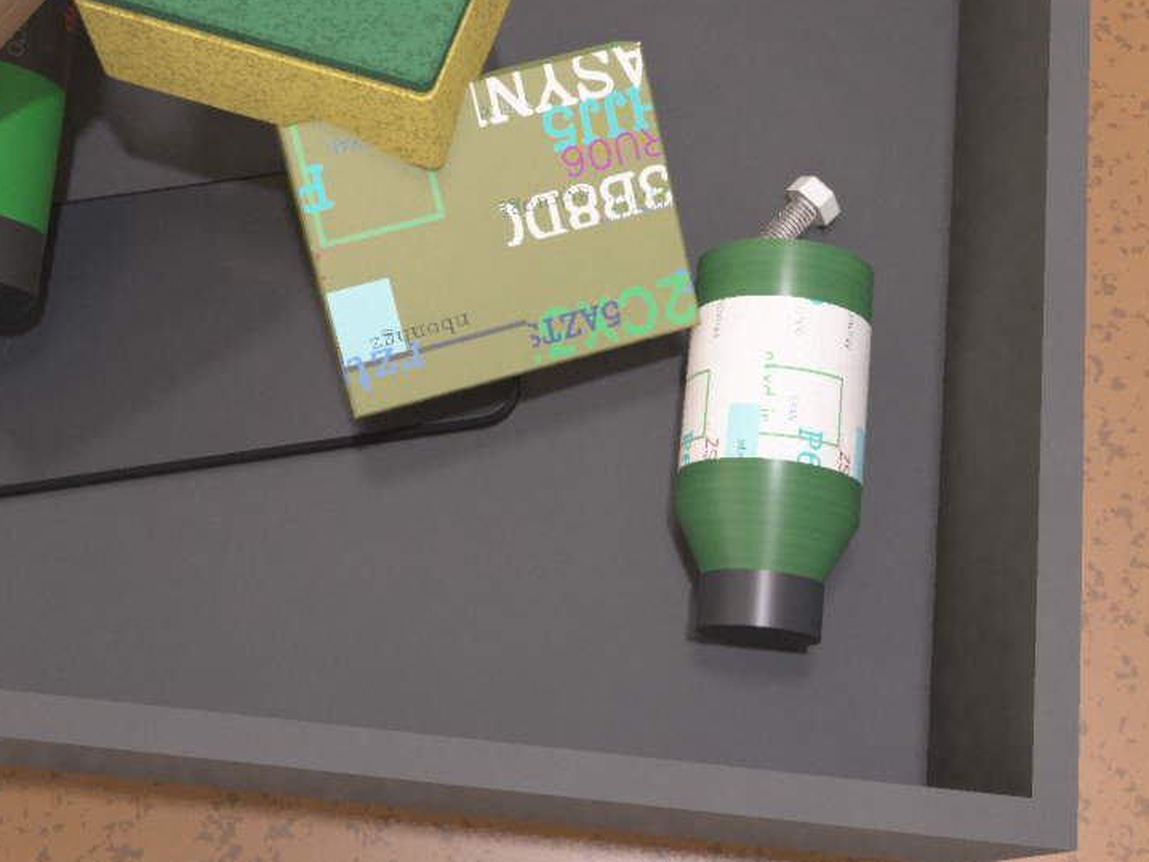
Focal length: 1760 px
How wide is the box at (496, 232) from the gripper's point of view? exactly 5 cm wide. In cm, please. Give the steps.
Real span = 5.0 cm (from the question)
So the width is 5.0 cm.
